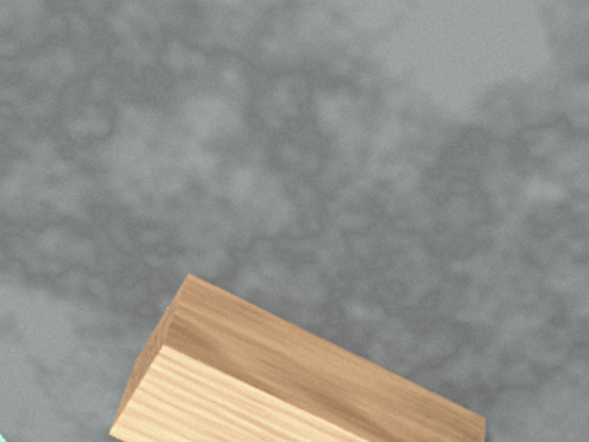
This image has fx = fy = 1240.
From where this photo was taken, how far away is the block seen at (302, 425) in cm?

26cm

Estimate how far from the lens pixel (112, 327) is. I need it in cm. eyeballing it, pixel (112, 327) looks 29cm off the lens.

28cm

